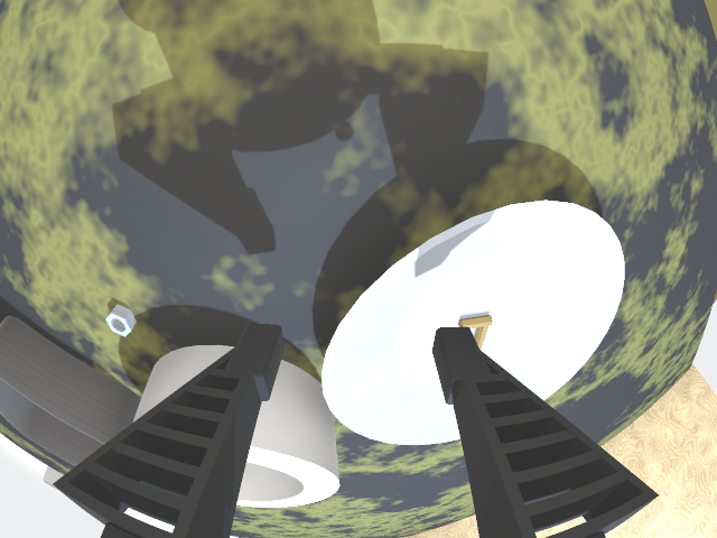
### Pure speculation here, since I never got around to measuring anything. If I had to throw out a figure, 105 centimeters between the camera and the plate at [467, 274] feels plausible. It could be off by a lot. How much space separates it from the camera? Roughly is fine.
~12 centimeters

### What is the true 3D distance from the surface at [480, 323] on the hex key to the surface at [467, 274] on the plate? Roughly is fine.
~3 centimeters

